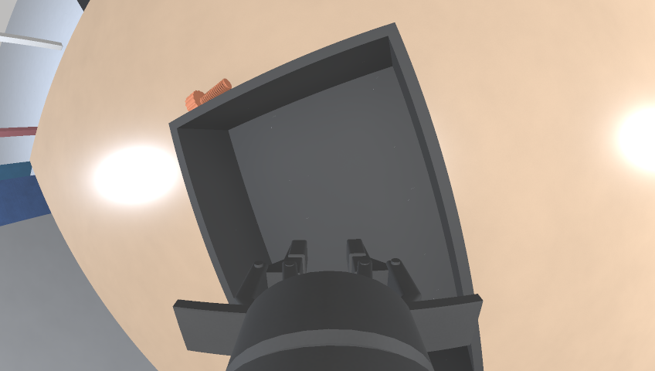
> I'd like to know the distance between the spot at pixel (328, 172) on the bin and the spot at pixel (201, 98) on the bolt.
The 3D distance between the spot at pixel (328, 172) on the bin and the spot at pixel (201, 98) on the bolt comes to 0.111 metres.
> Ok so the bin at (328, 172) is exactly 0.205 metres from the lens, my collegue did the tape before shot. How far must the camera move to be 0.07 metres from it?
That would be 0.135 metres.
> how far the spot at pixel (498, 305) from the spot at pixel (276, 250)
The distance from the spot at pixel (498, 305) to the spot at pixel (276, 250) is 0.176 metres.
